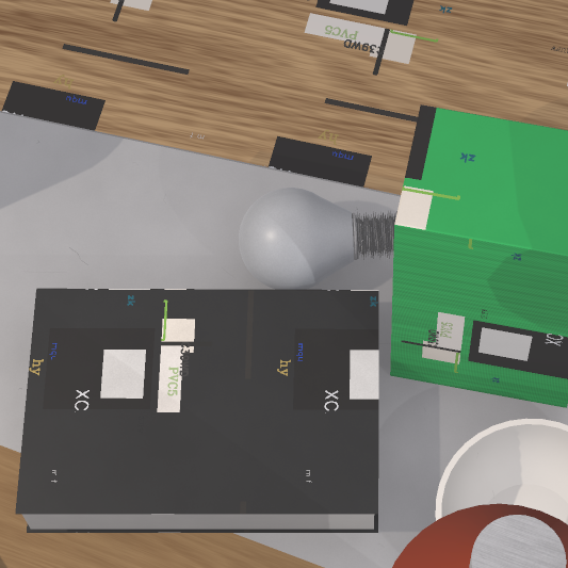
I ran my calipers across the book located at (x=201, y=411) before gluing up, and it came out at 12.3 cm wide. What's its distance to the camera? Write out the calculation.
True size = 12.3 cm (your figure)
Opposite edges: (197, 289), (197, 532)
Apparent size = 532 - 289 = 243 px
Focal length: about 1760 px
Depth = focal length * true size / apparent size = 1760 * 12.3 / 243 = 89.1 cm
